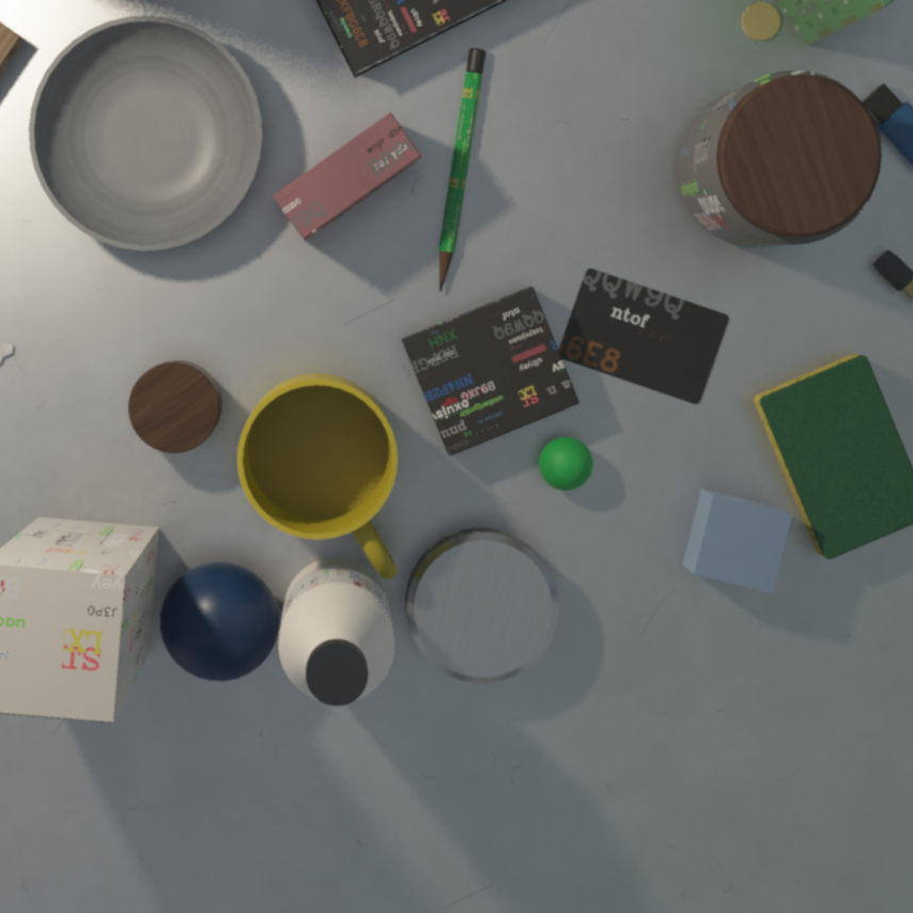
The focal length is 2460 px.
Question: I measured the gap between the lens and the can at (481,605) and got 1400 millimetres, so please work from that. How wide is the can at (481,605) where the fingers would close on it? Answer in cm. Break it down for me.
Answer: Distance from the camera = 140.0 cm (as stated)
Edges: (405, 605), (557, 605)
Span in pixels = 557 - 405 = 152 px
Physical span = distance from the camera * span in pixels / focal length = 140.0 * 152 / 2460 = 8.7 cm
